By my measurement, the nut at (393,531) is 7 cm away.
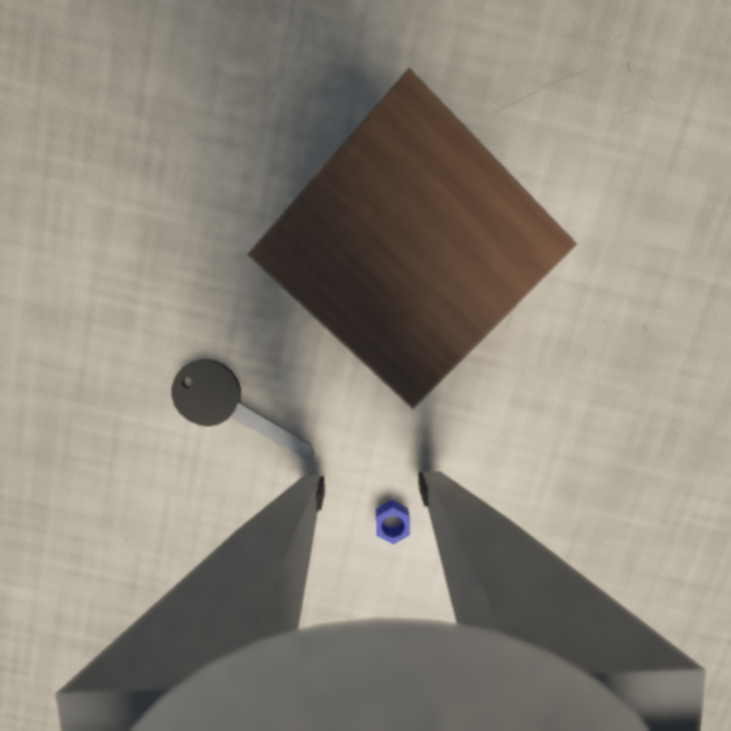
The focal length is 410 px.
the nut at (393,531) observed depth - 7 cm
